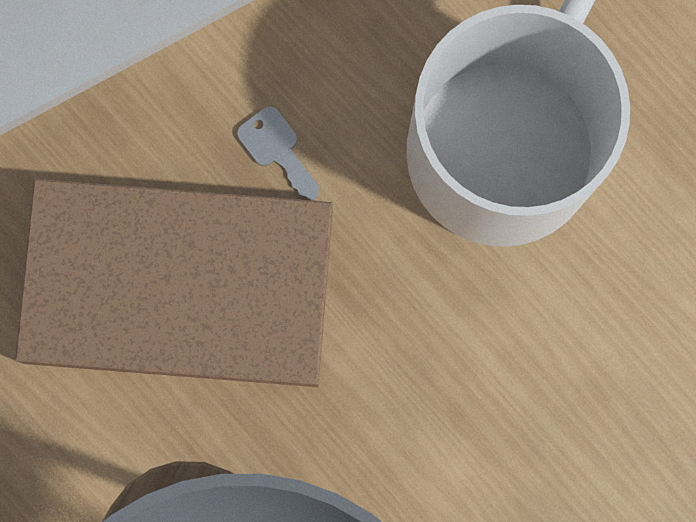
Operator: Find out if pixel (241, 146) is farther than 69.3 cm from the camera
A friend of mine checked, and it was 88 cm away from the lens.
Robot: yes
